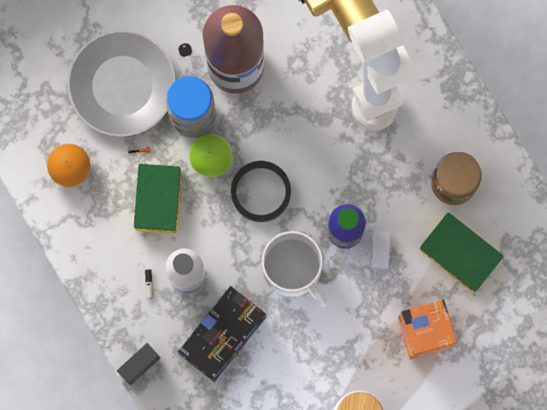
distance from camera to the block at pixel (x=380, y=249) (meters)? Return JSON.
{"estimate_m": 3.41}
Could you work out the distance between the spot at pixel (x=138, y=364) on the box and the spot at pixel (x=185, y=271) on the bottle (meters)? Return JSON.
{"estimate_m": 0.19}
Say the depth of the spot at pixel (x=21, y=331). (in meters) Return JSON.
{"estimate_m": 4.3}
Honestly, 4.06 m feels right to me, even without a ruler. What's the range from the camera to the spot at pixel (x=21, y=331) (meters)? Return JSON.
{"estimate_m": 4.3}
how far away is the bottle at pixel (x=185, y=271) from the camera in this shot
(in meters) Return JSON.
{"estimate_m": 3.25}
